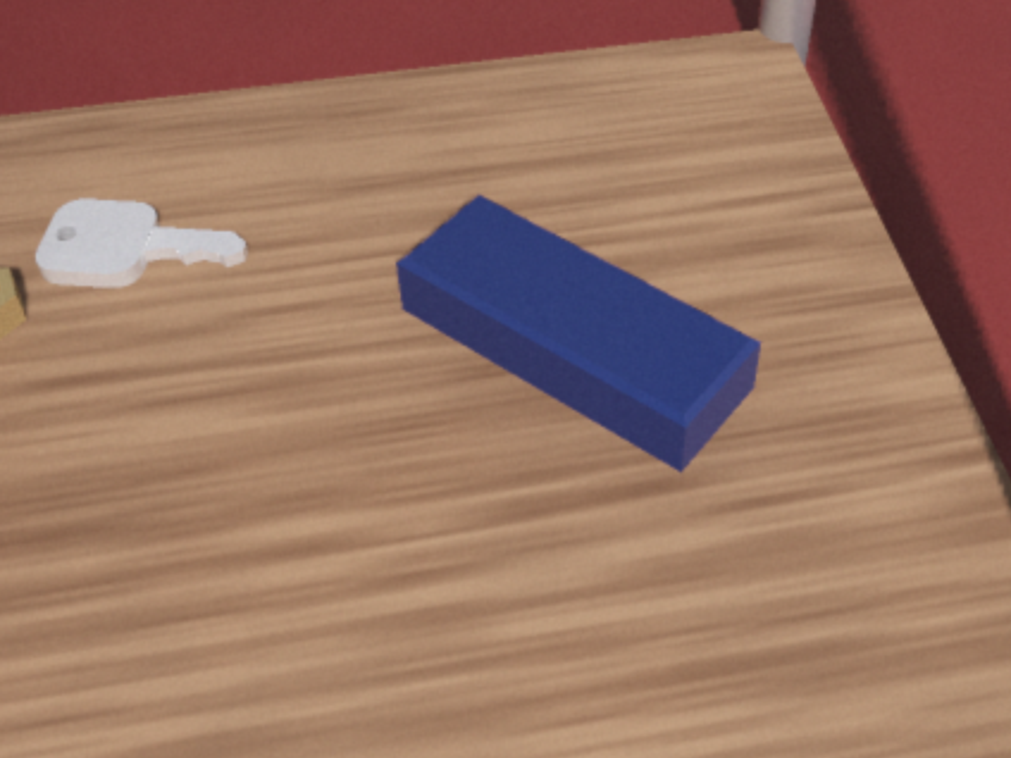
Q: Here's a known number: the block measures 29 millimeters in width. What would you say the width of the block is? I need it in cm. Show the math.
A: Physical size = 2.9 cm (given)
Answer: 2.9 cm
